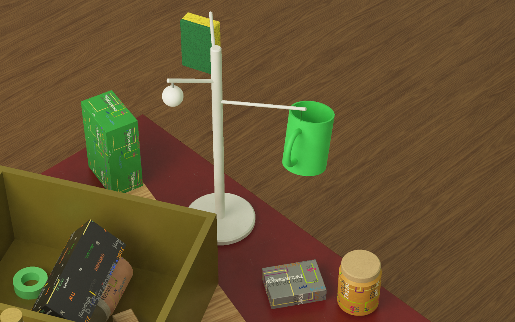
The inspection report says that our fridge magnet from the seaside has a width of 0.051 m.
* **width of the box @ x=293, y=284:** 0.1 m
